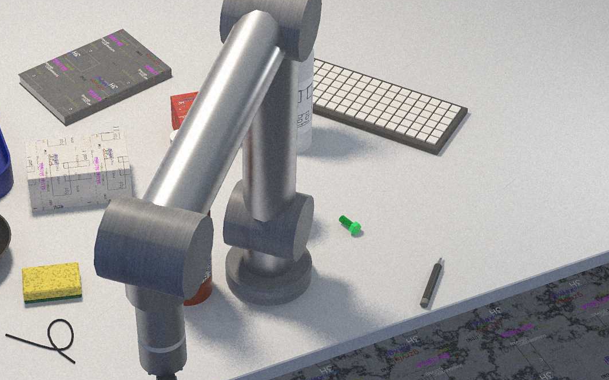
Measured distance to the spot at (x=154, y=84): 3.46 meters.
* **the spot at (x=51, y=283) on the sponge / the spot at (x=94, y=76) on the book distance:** 0.67 meters
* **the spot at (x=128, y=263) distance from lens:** 2.22 meters
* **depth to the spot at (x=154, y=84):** 3.46 meters
